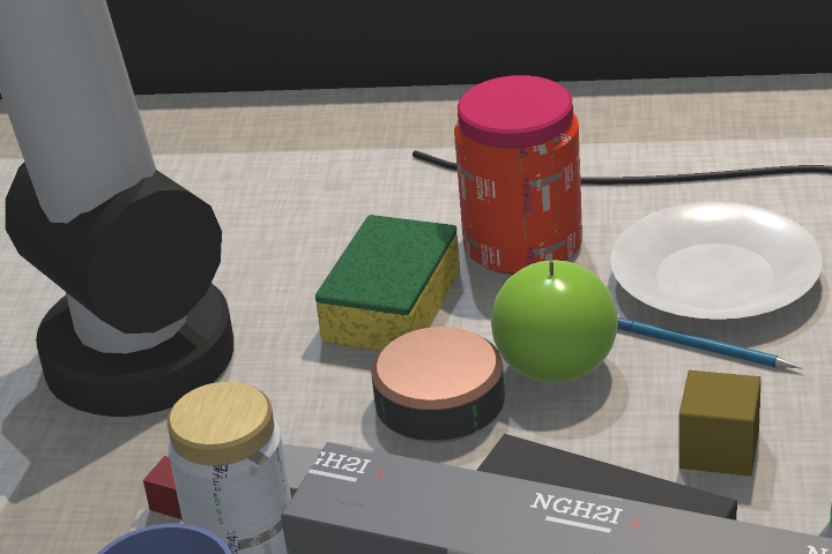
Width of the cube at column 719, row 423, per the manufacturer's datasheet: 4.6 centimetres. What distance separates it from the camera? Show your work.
True size = 4.6 cm (from the question)
Endpoints: (678, 419), (759, 426)
Apparent size = sqrt((759 - 678)^2 + (426 - 419)^2) = 81 px
Focal length ≈ 1760 px
Depth = focal length * true size / apparent size = 1760 * 4.6 / 81 = 100.0 cm
